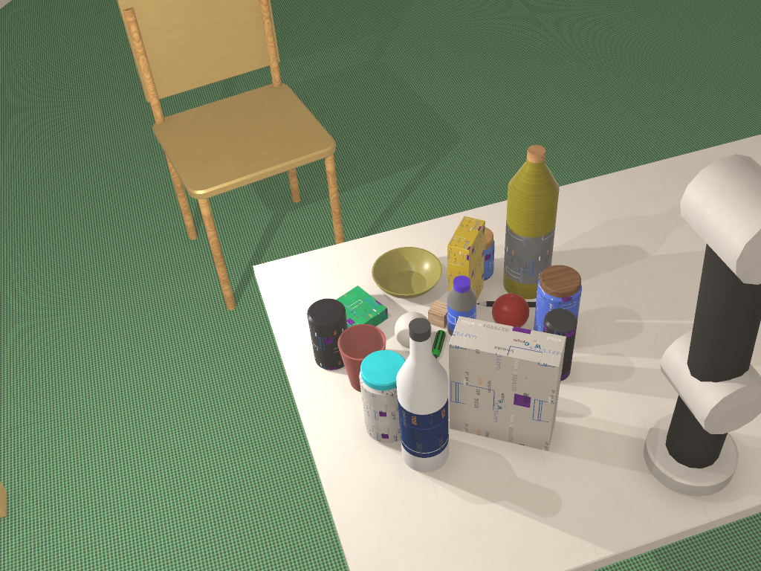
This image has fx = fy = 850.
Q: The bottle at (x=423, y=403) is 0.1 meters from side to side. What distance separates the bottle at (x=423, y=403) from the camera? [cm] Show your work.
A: Physical span: about 10.0 cm (given)
Opposite edges: (398, 395), (447, 394)
Span in pixels = sqrt((447 - 398)^2 + (395 - 394)^2) = 49 px
Distance from the camera = focal length * physical span / span in pixels = 850 * 10.0 / 49 = 173.5 cm
